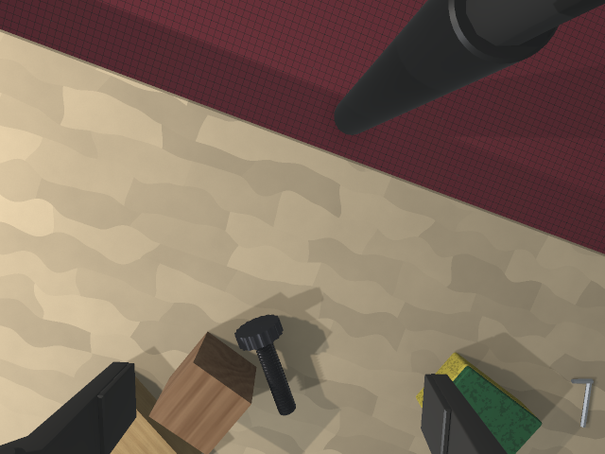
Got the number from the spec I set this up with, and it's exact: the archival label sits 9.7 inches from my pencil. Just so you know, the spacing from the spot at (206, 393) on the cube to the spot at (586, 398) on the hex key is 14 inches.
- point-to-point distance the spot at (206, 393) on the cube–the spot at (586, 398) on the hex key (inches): 14
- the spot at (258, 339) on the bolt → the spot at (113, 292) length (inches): 5.3
